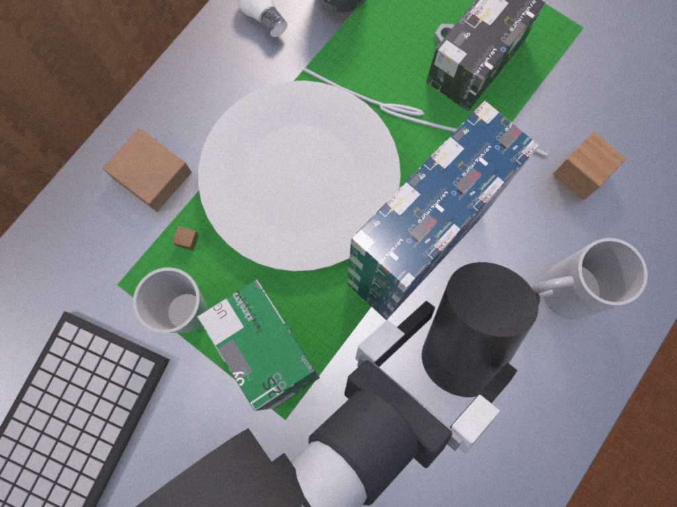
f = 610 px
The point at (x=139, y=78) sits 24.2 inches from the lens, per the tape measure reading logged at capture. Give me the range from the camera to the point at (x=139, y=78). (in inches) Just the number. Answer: 24.2
